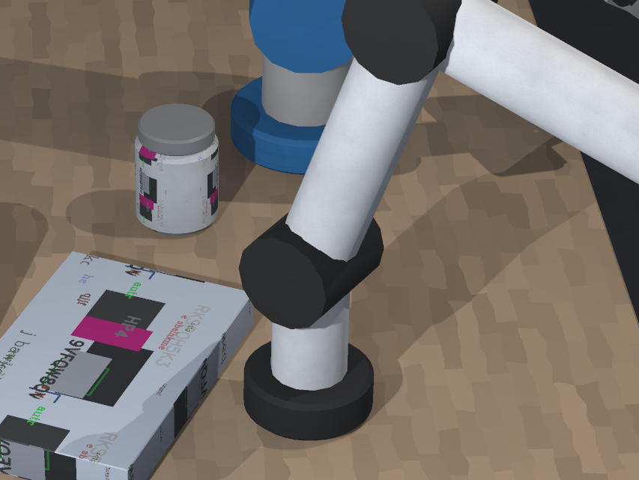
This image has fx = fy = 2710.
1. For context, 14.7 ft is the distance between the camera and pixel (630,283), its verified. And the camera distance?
14.7 ft
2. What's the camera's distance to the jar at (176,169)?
Approx. 8.5 ft
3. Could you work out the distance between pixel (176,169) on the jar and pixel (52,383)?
Approx. 1 ft
